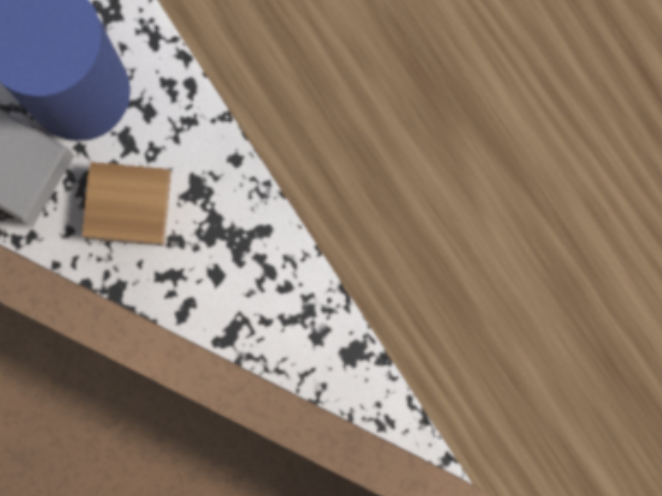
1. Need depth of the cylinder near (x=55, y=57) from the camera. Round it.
approx. 41 centimetres
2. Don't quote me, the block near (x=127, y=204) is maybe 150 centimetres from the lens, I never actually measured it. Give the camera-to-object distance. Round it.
approx. 48 centimetres
